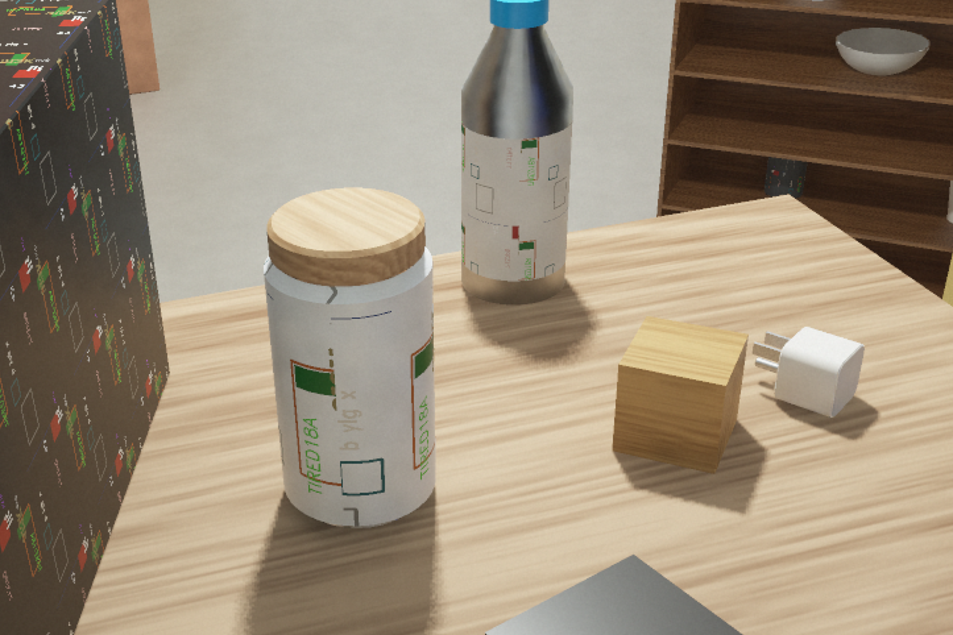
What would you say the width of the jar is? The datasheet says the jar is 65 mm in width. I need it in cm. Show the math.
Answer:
True size ≈ 6.5 cm (your figure)
So the width is 6.5 cm.
